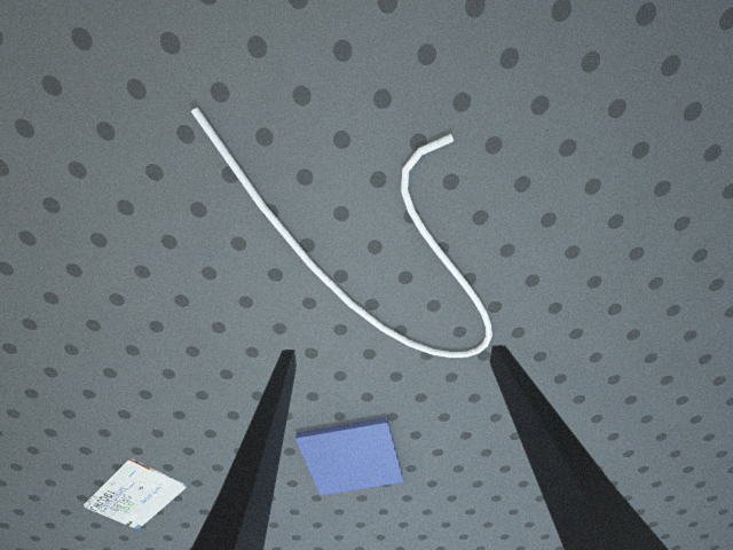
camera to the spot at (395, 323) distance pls 0.26 m
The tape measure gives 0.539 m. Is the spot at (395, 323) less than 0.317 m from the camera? no
